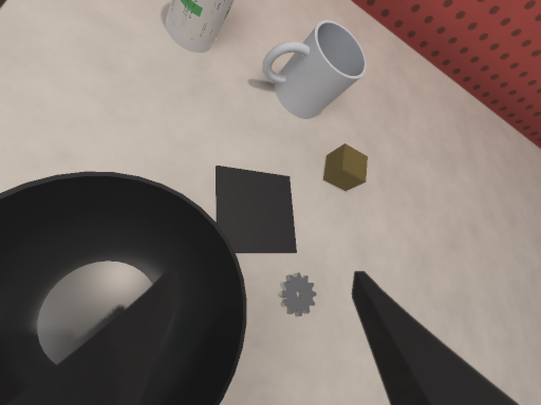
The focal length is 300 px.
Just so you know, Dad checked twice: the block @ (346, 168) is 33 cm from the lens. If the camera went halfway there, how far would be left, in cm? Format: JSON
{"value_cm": 16.5}

